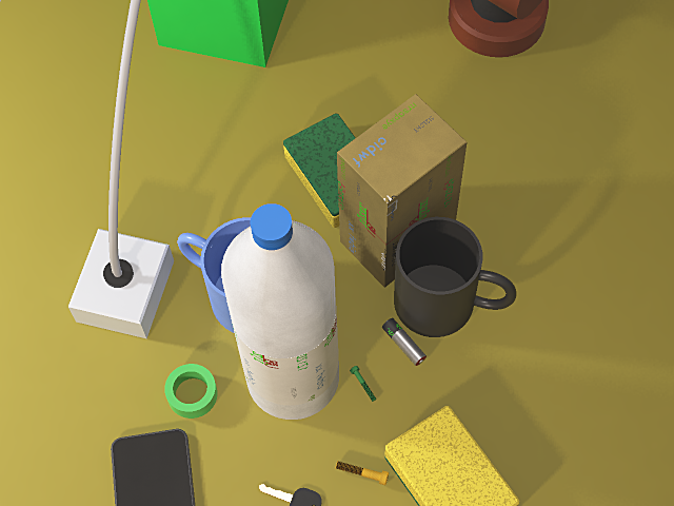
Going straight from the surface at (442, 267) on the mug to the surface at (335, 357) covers 17.8 cm.
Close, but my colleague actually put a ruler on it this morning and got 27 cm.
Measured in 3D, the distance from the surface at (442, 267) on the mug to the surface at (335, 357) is 27 cm.
